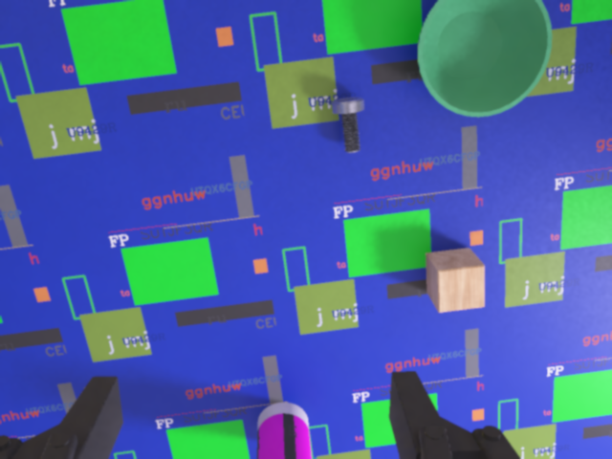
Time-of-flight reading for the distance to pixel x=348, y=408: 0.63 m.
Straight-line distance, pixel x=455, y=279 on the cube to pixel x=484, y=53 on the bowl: 0.21 m.
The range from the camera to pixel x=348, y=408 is 0.63 m.
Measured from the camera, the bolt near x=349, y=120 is 0.5 m away.
